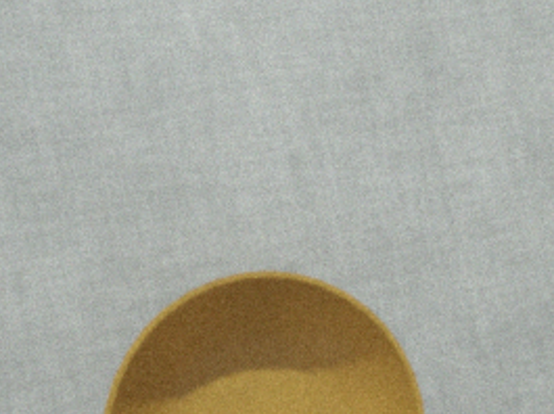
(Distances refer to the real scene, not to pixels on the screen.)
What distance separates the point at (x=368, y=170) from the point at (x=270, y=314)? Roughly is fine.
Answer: 11 centimetres
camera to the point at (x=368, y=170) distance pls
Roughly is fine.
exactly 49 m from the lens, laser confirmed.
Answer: I think there's been a mix-up: it looks like 49 centimetres, not 49 m.
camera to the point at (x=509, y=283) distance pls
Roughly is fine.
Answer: 49 centimetres
